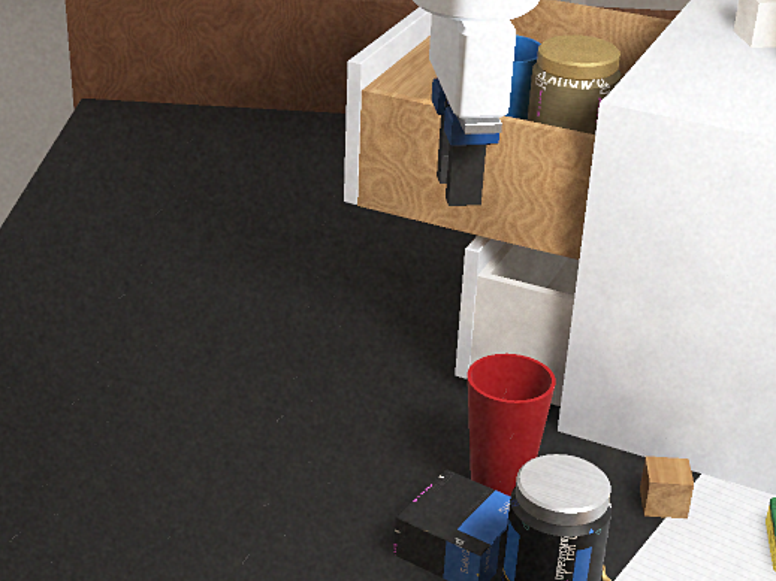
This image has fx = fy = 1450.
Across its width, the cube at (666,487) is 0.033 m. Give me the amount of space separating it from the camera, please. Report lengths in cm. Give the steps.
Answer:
Actual size ≈ 3.3 cm, as given
Edges: (640, 485), (692, 489)
Size in pixels = √((692 - 640)² + (489 - 485)²) = 52 px
Distance = focal length × actual size / size in pixels = 1450 × 3.3 / 52 = 92.0 cm
